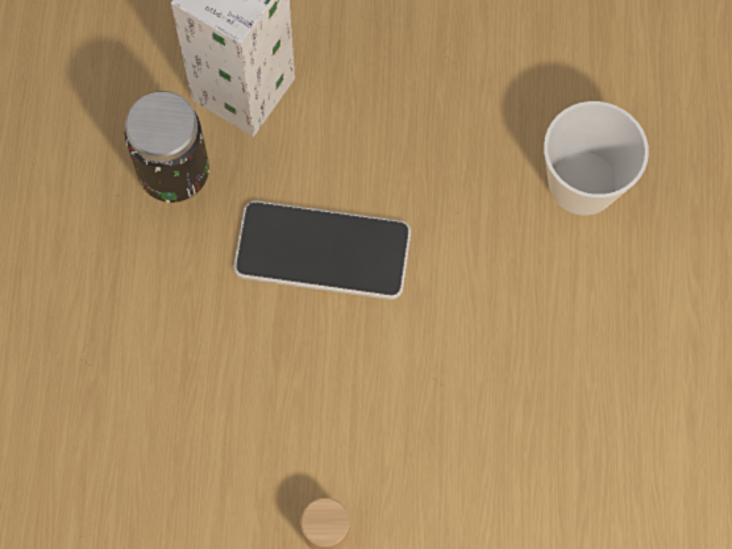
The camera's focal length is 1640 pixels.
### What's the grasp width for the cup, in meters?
0.09 meters

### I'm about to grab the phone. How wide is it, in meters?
0.07 meters

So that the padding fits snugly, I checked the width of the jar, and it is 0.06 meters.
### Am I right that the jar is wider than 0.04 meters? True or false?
True

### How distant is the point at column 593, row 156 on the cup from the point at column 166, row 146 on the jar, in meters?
0.37 meters

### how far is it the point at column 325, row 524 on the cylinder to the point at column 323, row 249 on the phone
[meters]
0.24 meters

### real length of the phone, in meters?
0.14 meters

